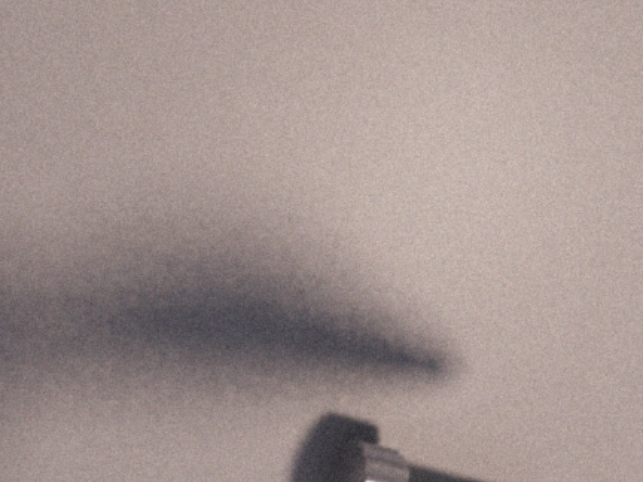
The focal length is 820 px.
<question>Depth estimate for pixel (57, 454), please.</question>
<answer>Pixel (57, 454) sits 5.3in from the camera.</answer>
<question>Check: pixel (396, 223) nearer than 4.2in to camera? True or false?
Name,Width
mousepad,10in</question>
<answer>false</answer>
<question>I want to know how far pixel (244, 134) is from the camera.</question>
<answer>The range from the camera to pixel (244, 134) is 4.9in.</answer>
